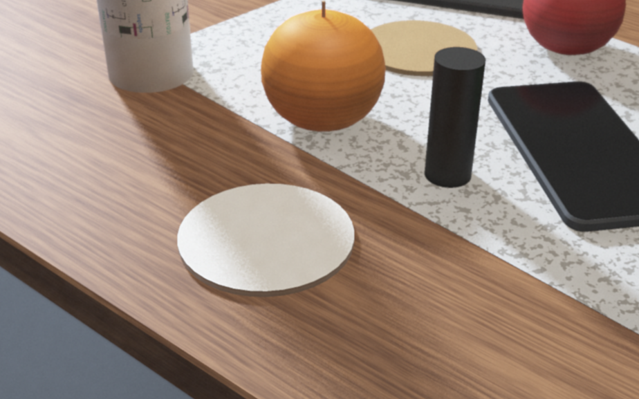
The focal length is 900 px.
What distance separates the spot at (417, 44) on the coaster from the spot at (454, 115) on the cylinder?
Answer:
approx. 18.9 cm
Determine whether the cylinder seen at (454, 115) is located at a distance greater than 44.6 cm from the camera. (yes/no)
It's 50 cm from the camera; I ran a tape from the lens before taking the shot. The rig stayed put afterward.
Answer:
yes
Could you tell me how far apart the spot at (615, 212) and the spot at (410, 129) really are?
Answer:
approx. 14.6 cm
